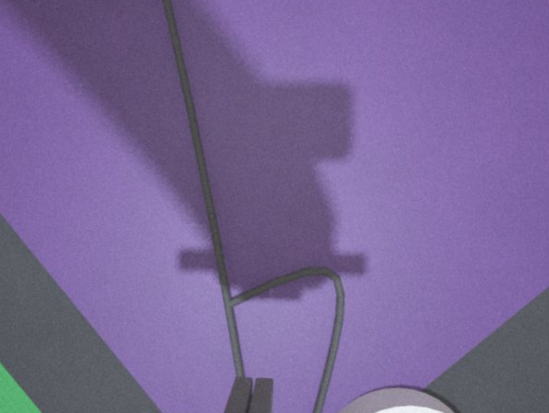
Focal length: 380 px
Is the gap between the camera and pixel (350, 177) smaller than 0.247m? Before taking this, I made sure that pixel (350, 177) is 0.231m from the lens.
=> Yes
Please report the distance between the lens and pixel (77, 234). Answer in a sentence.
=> The depth of pixel (77, 234) is 0.23m.
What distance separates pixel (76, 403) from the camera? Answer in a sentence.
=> In camera coordinates, pixel (76, 403) has a depth of 0.23m.
